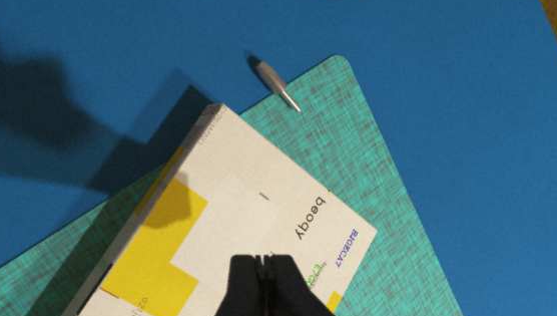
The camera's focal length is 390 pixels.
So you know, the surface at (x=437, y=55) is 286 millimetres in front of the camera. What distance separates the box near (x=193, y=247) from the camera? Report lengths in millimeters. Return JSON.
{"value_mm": 181}

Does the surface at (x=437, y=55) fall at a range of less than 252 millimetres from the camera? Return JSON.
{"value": false}

